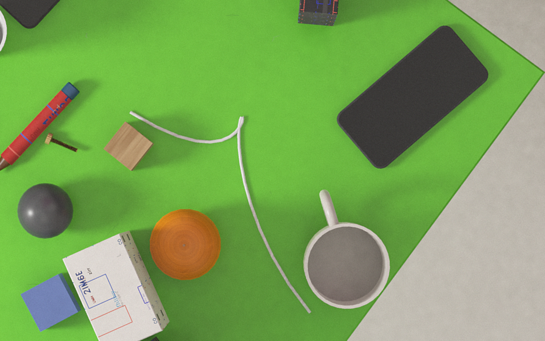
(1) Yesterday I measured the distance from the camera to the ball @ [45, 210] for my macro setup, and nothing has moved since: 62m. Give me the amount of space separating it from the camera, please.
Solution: I think there's been a mix-up: it looks like 2.54m, not 62m.
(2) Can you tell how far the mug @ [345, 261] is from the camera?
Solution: about 2.59m
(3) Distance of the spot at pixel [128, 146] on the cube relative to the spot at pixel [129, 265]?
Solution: about 0.17m
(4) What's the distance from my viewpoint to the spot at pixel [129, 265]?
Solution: about 2.43m
